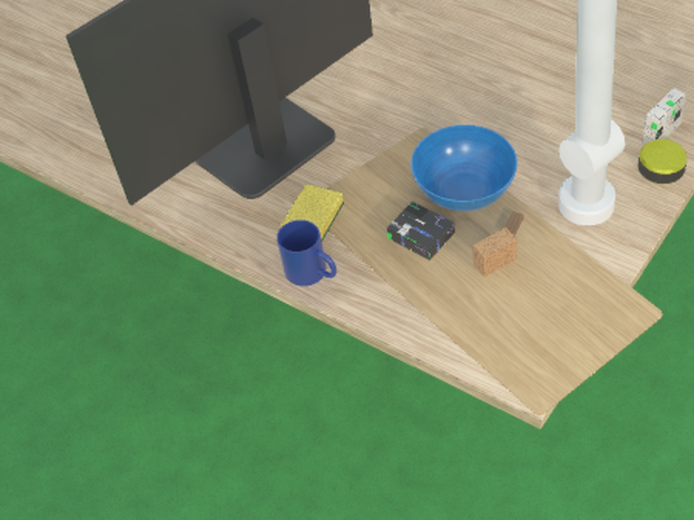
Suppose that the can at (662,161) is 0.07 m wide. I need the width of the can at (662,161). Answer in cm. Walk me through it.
True size = 7.0 cm, as given
There's nothing to calculate: the width is 7.0 cm.
